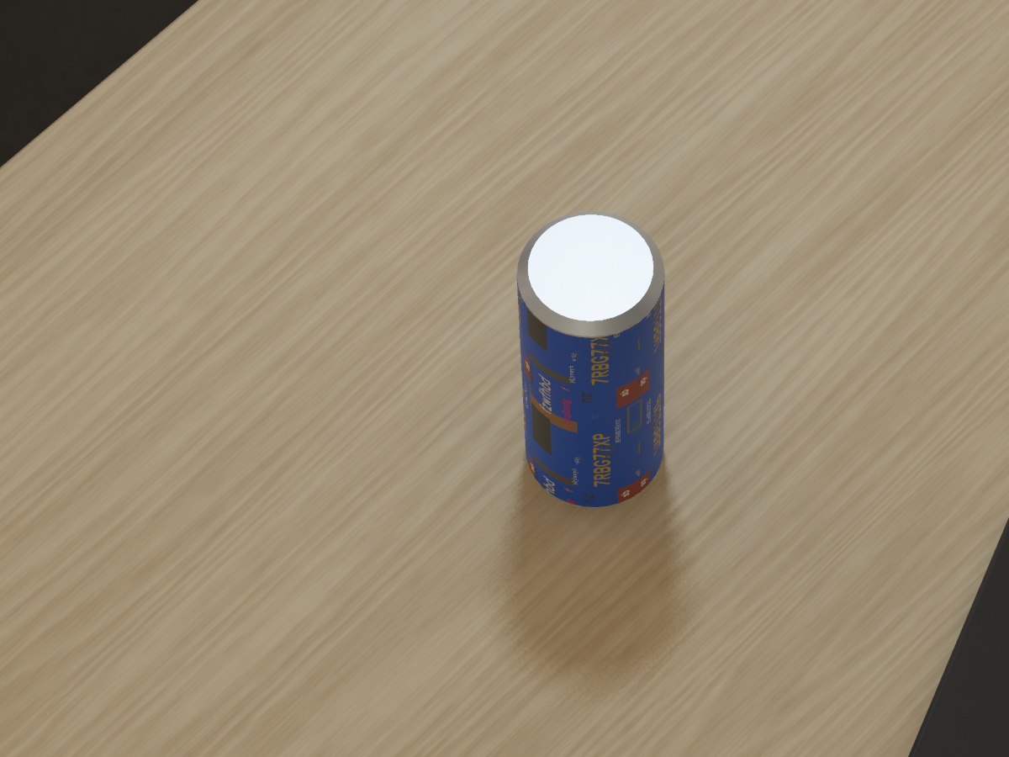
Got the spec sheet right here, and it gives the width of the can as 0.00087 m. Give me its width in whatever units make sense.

It looks closer to 0.05 m, so I'd double-check that 0.00087 m.

